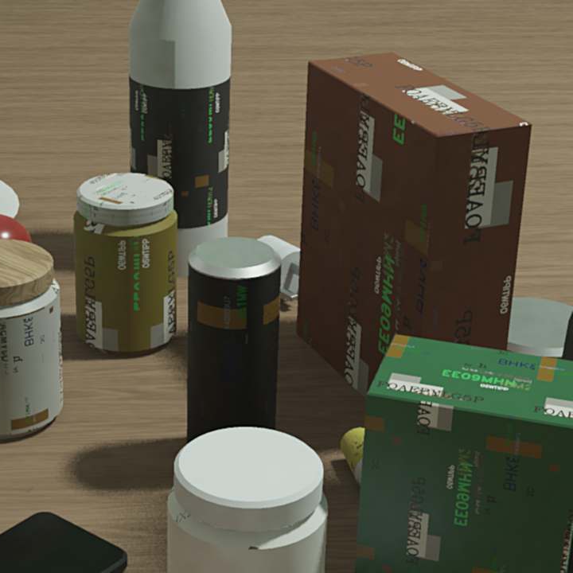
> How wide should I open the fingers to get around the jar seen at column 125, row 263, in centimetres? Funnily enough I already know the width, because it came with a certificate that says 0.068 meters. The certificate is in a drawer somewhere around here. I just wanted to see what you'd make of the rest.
6.8 centimeters
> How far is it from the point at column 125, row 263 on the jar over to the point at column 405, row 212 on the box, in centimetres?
20.1 centimeters
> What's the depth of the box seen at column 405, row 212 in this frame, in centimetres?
85.1 centimeters
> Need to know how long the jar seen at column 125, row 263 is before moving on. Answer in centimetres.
12.3 centimeters
